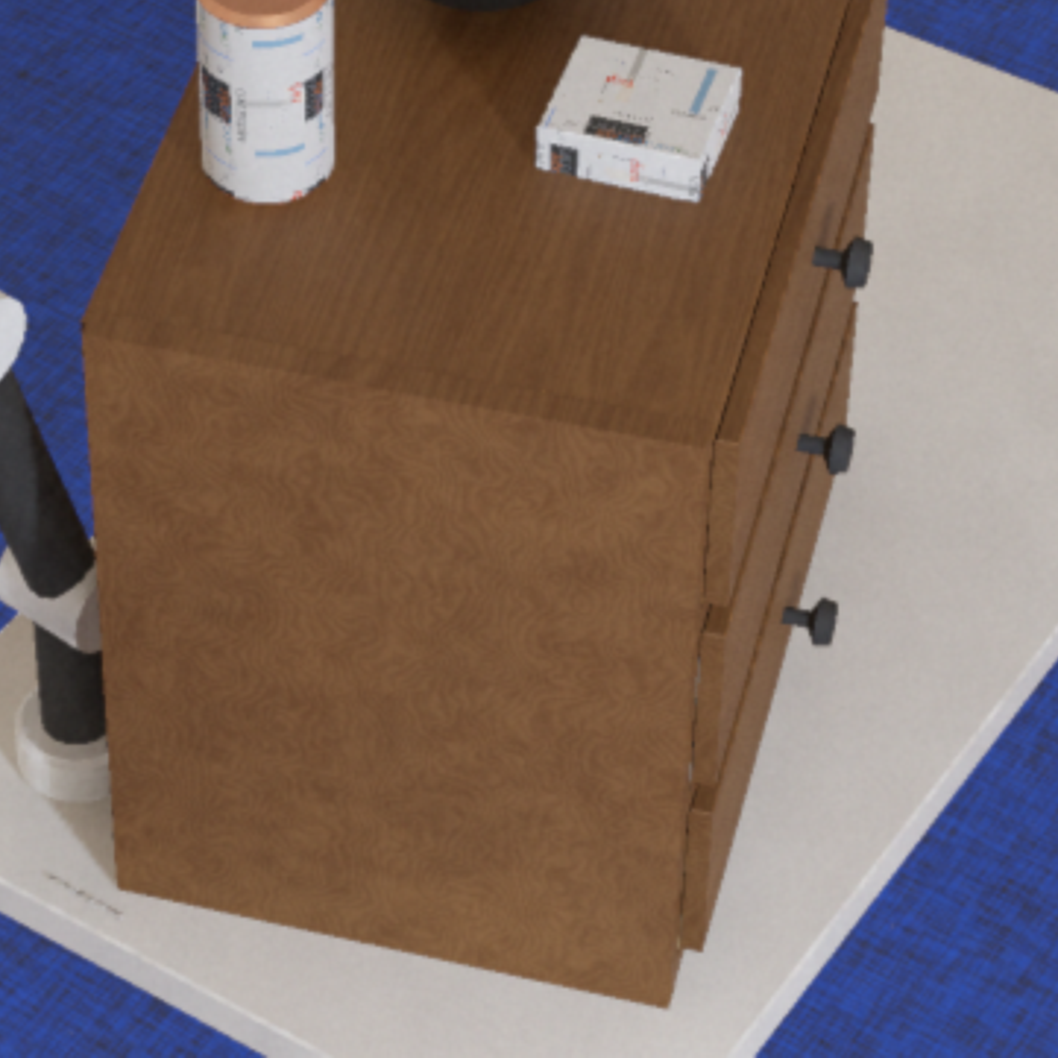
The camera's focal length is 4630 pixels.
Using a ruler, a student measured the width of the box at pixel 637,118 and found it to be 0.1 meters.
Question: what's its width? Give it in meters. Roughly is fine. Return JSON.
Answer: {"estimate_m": 0.1}

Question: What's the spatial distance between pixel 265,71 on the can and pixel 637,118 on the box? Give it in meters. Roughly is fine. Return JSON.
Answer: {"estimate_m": 0.2}

